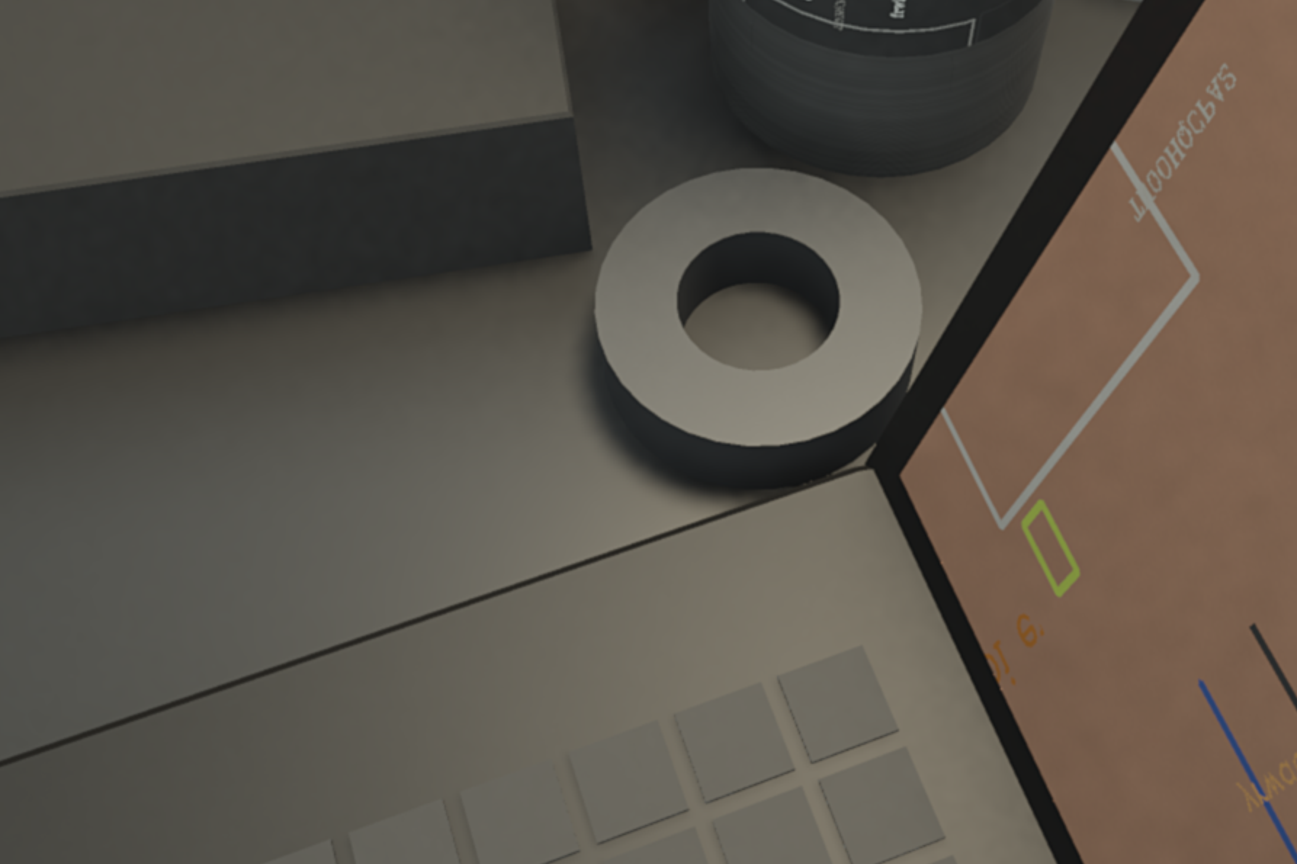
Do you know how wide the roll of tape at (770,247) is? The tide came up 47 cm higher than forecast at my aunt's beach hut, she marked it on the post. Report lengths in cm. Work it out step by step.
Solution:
Depth ~ 30.1 cm
Edges: (597, 328), (918, 328)
Size in pixels = 918 - 597 = 321 px
Focal length ~ 1560 px
Actual size = depth * size in pixels / focal length = 30.1 * 321 / 1560 = 6.2 cm
